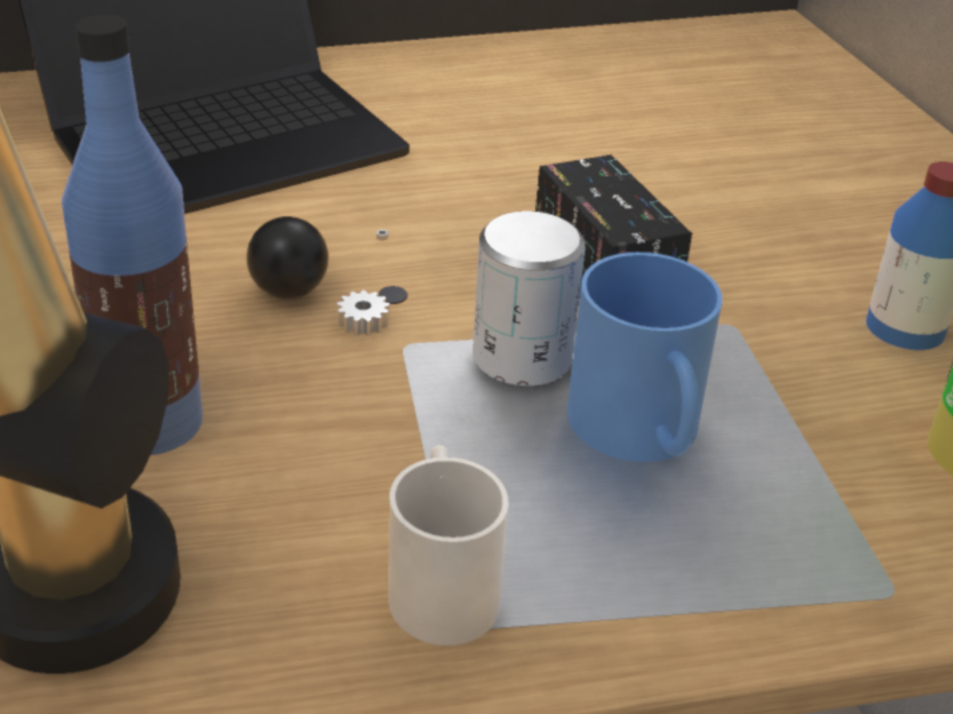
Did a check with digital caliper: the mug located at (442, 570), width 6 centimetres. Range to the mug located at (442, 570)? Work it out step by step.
True size = 6.0 cm (as stated)
Edges: (389, 544), (503, 547)
Apparent size = √((503 − 389)² + (547 − 544)²) = 114 px
Focal length ≈ 1230 px
Distance from the camera = focal length × true size / apparent size = 1230 × 6.0 / 114 = 64.7 cm
